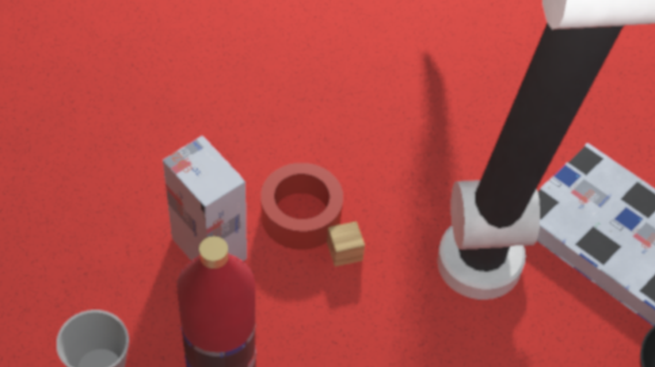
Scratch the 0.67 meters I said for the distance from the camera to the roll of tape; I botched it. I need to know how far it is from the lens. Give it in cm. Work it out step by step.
Actual size ≈ 11.0 cm
Opposite edges: (261, 205), (342, 205)
Size in the image = 342 − 261 = 81 px
Focal length ≈ 1200 px
Distance from the camera = focal length × actual size ÷ size in the image = 1200 × 11.0 ÷ 81 = 163.0 cm
